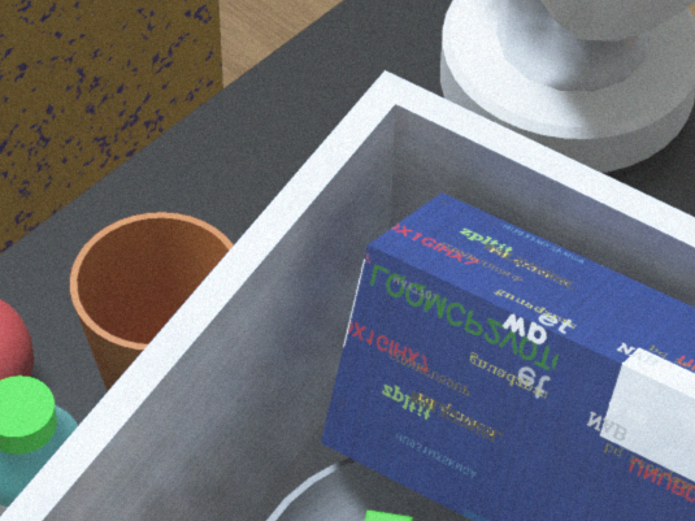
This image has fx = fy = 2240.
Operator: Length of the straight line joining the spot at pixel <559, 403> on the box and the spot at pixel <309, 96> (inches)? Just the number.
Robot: 13.7
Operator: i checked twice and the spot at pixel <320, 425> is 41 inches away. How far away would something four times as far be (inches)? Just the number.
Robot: 164
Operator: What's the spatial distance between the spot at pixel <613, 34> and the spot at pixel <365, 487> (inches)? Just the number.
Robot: 10.5
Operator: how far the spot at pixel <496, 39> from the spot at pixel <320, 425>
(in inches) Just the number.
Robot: 9.3
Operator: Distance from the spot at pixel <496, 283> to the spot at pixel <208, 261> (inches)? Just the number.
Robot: 7.3
